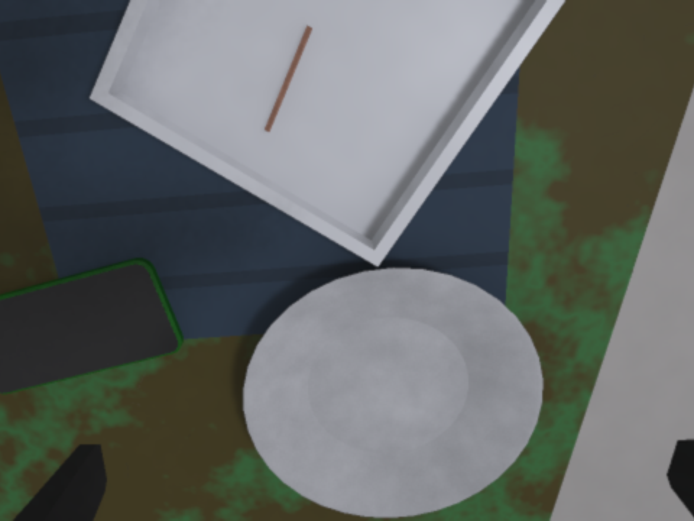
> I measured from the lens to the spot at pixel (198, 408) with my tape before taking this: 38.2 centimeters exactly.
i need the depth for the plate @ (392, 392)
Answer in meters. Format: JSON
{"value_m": 0.379}
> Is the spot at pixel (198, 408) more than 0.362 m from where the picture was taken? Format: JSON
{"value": true}
